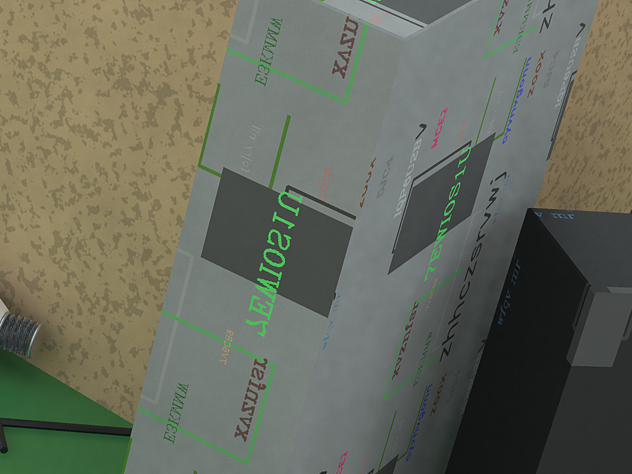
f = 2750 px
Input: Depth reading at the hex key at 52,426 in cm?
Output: The camera is separated from the hex key at 52,426 by 117.4 cm.
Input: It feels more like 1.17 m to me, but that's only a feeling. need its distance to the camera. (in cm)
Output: The z-distance from the camera to the hex key at 52,426 is 117.4 cm.
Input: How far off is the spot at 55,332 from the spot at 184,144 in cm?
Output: The distance from the spot at 184,144 to the spot at 55,332 is 12.1 cm.
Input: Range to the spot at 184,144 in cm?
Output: The distance from the camera to the spot at 184,144 is 114 cm.
